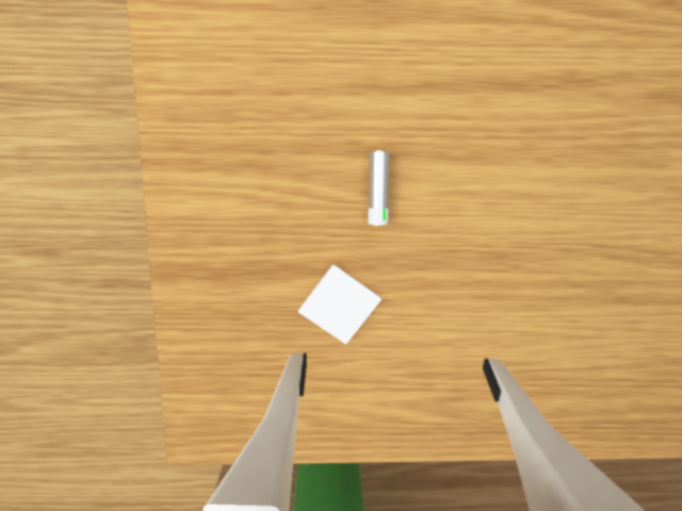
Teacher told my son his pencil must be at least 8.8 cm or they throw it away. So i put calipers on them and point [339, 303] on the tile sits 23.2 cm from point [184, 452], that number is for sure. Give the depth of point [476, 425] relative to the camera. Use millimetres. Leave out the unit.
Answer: 500
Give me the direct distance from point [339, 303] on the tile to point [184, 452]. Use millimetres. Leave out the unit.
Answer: 232
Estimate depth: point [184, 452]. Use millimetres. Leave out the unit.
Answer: 495
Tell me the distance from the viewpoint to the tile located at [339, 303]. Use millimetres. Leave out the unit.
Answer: 456
